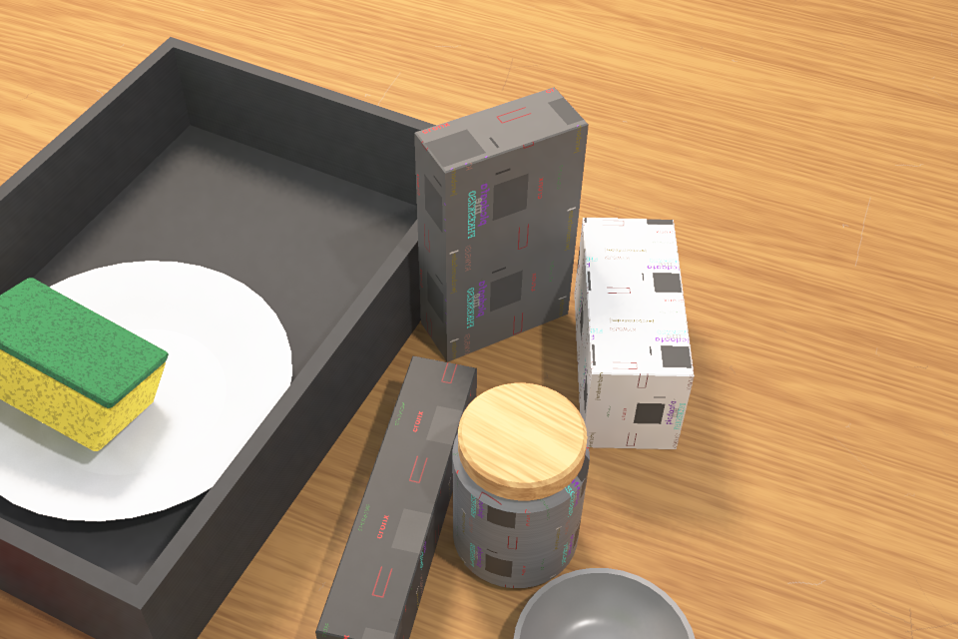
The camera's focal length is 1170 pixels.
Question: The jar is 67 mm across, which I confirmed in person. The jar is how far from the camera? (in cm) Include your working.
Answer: Actual size ~ 6.7 cm, as given
Edges: (453, 485), (585, 485)
Size in the image = 585 - 453 = 132 px
Depth = focal length * actual size / size in the image = 1170 * 6.7 / 132 = 59.4 cm
